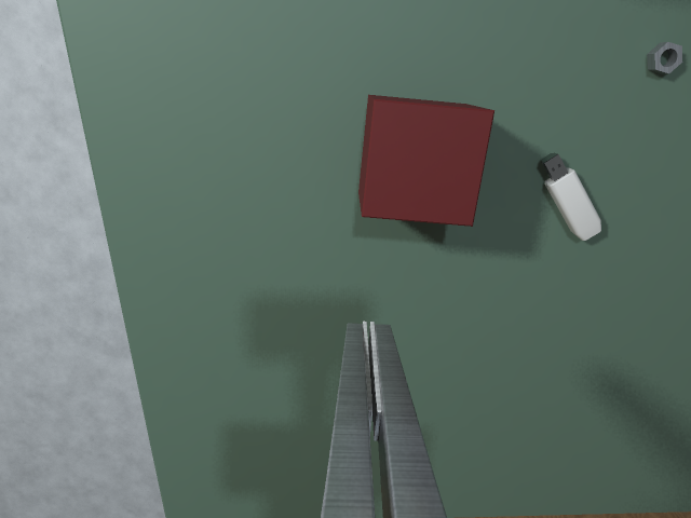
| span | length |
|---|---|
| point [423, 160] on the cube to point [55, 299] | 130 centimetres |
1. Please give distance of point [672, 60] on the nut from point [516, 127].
Approximately 7.5 centimetres
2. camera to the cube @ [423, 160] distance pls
Approximately 20.2 centimetres
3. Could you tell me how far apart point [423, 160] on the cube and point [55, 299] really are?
130 centimetres
